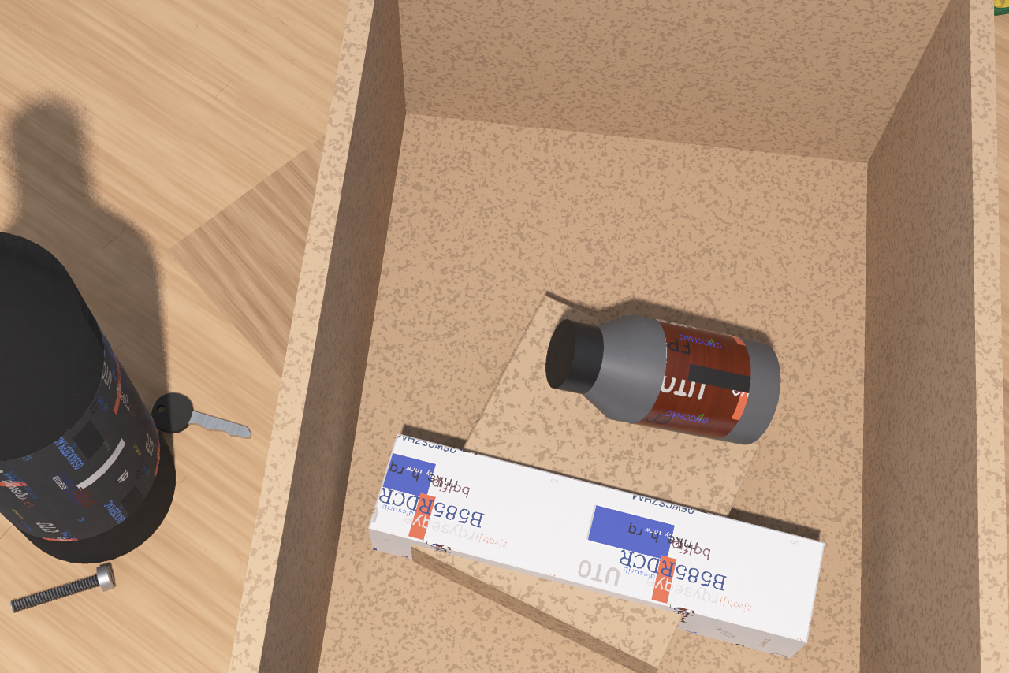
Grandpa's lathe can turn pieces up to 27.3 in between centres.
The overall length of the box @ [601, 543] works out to 7.6 in.
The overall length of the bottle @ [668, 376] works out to 4 in.
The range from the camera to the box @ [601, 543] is 25.3 in.
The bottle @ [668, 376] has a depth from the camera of 24.3 in.
